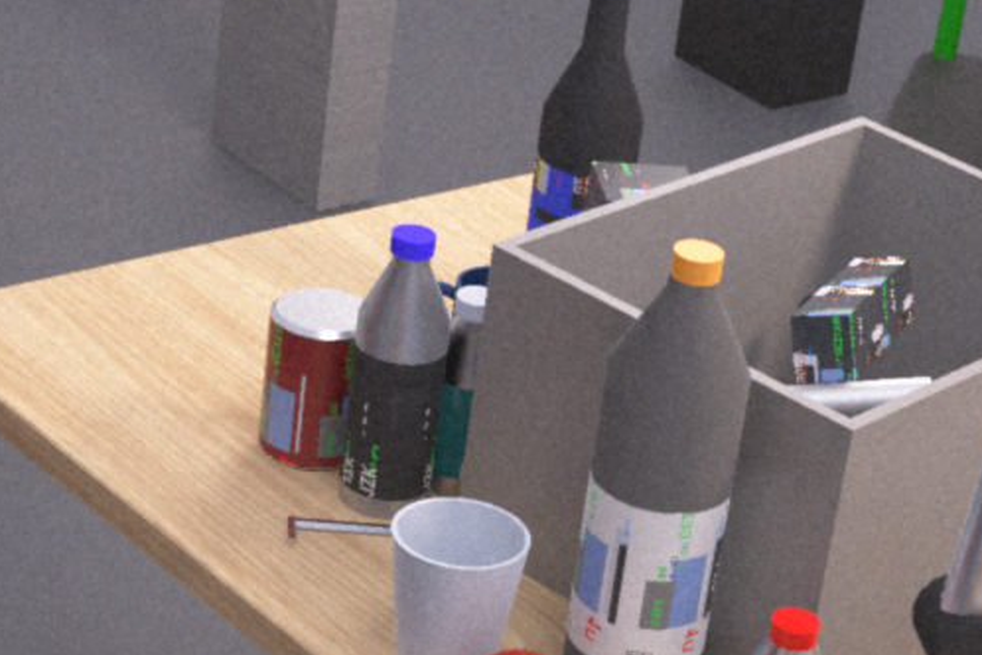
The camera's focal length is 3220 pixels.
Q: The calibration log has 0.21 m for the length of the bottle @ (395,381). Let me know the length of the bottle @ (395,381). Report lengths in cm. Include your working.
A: Real size = 21.0 cm (your figure)
There's nothing to calculate: the length is 21.0 cm.
